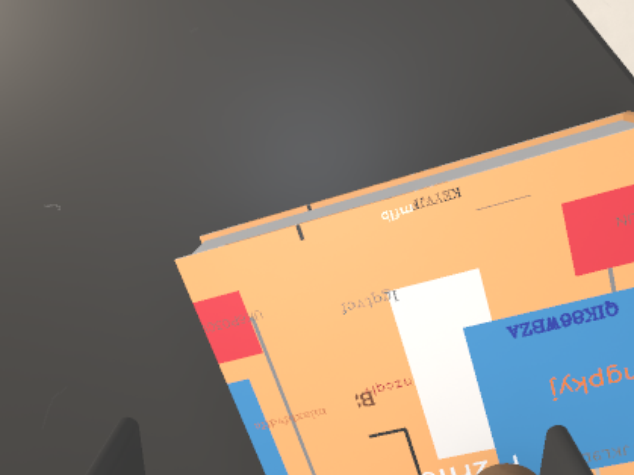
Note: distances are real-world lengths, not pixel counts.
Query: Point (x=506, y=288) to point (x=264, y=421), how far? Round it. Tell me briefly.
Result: roughly 9 cm
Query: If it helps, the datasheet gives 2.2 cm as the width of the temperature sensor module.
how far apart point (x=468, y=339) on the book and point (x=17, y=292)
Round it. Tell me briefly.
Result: Somewhere around 17 cm.
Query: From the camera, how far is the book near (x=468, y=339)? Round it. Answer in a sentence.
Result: The depth is 17 cm.
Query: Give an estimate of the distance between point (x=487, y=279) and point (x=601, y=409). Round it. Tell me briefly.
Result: Just about 6 cm.
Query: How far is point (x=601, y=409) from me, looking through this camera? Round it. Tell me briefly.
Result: 17 cm from the camera.
